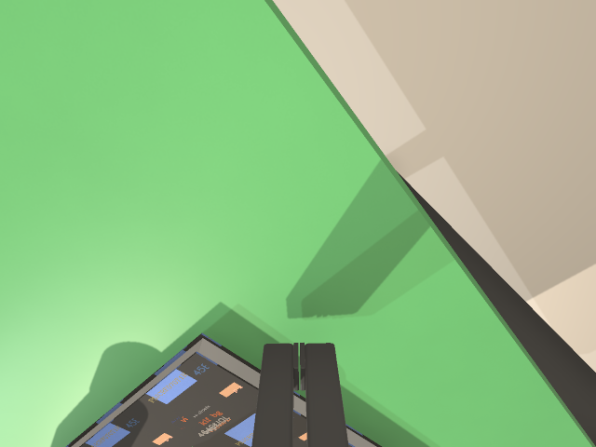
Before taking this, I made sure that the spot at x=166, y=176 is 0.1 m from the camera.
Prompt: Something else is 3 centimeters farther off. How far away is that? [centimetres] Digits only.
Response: 13

